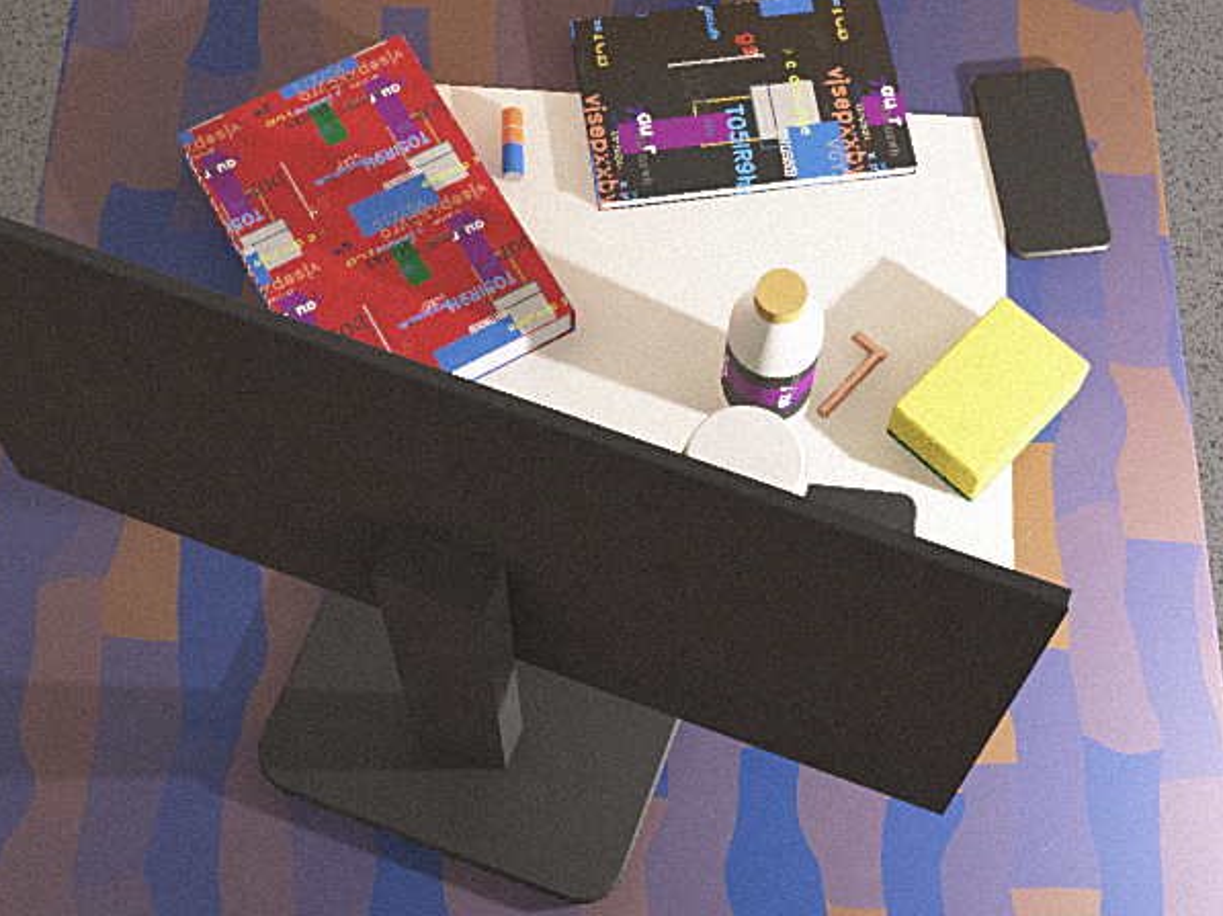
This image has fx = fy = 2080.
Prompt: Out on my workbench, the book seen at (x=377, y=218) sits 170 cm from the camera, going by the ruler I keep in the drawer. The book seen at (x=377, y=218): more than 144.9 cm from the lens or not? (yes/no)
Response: yes

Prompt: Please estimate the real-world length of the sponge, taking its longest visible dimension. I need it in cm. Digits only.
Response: 14.6

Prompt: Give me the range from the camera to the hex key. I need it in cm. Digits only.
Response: 167.6

